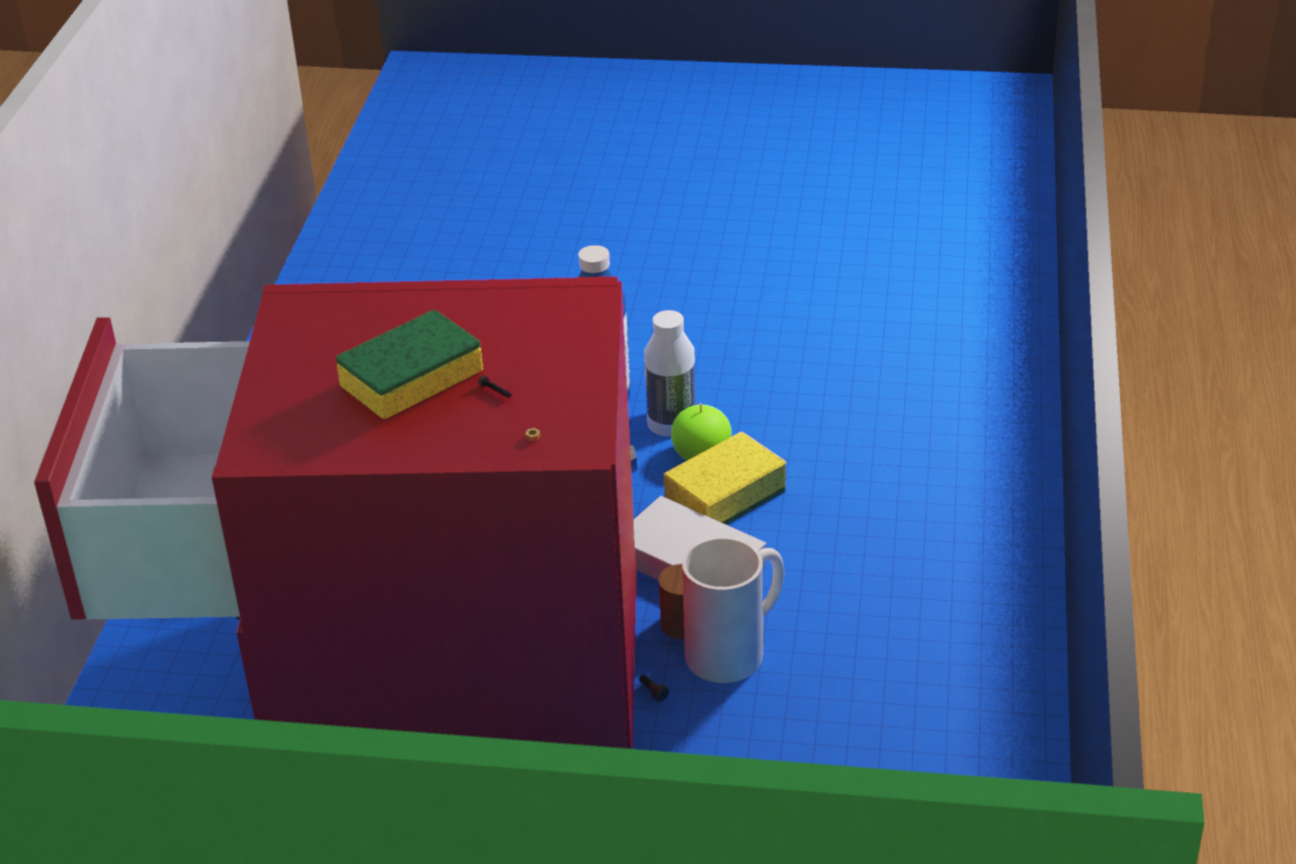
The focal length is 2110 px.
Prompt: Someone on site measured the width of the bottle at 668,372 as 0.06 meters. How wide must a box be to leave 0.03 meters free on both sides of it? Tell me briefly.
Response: That would be 0.12 meters.

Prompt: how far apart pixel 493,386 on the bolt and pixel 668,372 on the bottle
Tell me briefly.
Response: Pixel 493,386 on the bolt and pixel 668,372 on the bottle are 0.58 meters apart.

